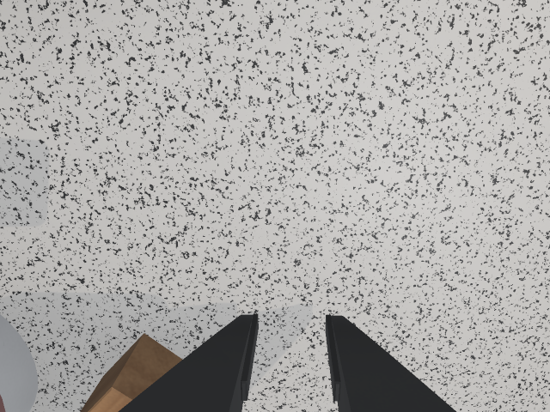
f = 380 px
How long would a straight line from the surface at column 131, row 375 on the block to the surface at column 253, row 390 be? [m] 0.043
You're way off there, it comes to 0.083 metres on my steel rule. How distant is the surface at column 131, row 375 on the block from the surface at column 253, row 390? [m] 0.083
